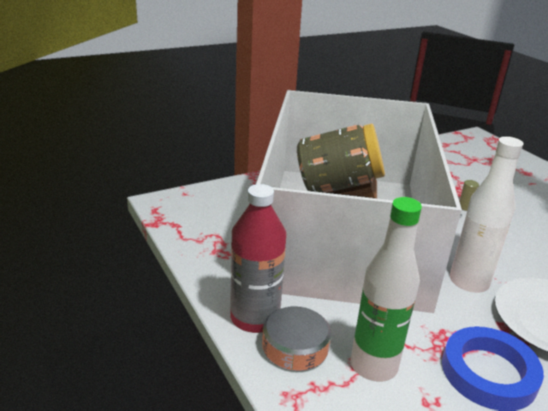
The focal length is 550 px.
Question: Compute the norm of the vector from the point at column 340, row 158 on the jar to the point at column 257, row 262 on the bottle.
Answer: ~19.6 cm

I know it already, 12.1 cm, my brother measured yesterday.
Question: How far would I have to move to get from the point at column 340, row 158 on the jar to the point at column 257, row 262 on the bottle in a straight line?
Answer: 12.1 cm

